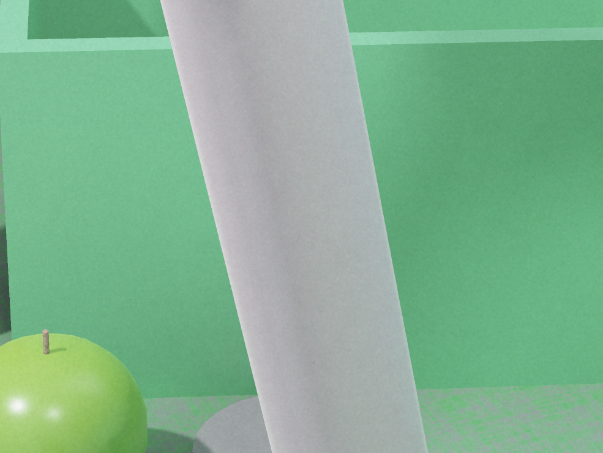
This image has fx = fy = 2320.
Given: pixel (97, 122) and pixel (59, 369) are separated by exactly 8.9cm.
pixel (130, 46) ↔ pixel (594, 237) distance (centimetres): 18
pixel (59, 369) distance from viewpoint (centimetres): 74.8
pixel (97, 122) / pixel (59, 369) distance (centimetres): 8.9
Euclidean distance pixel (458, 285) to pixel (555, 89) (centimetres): 8.2
